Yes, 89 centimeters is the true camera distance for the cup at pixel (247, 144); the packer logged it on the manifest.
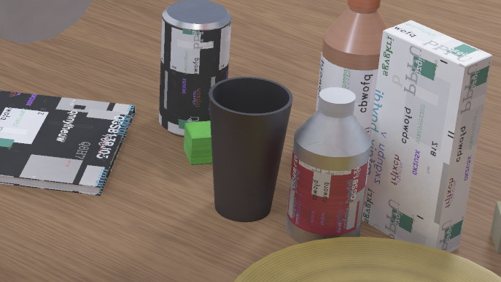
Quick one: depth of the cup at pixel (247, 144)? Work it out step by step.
Distance: about 89.0 cm (your figure)
So the depth is 89.0 cm.
